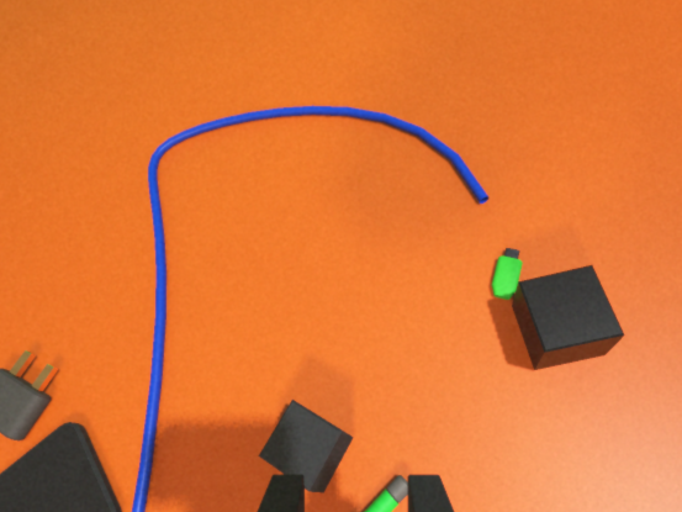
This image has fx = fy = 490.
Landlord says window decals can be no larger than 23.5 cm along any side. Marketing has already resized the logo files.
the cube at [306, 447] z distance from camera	23.7 cm
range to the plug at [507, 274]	27.8 cm
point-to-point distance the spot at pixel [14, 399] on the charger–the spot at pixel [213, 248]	14.8 cm
